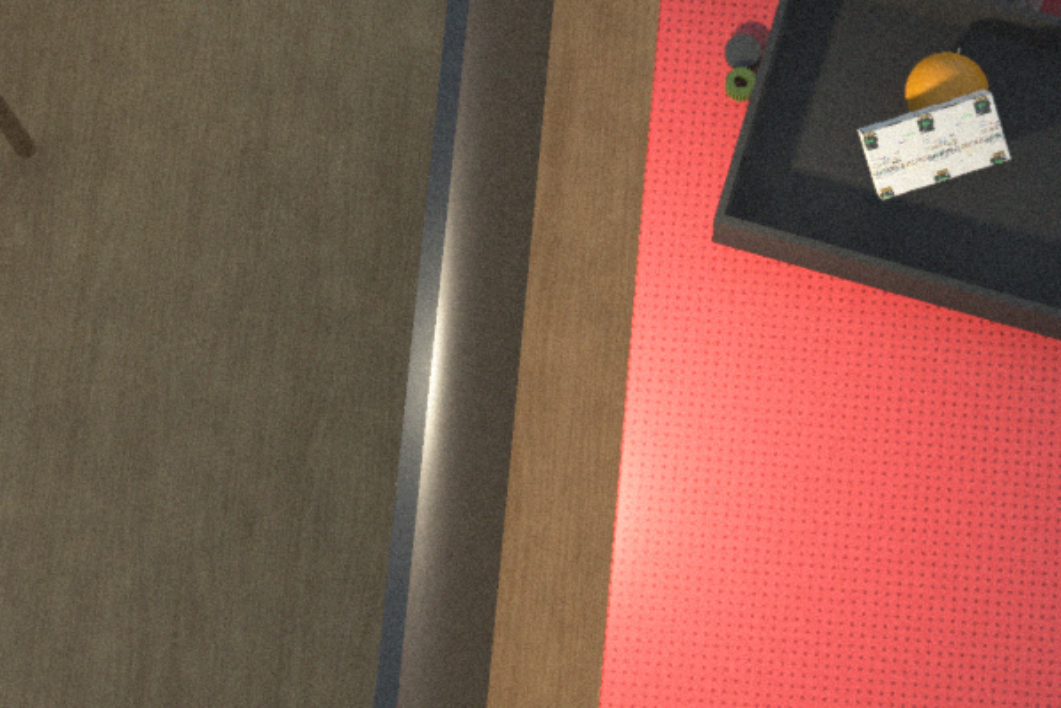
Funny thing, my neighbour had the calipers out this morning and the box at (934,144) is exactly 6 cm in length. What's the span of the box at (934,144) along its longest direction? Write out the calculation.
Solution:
True size = 6.0 cm (your figure)
Answer: 6.0 cm
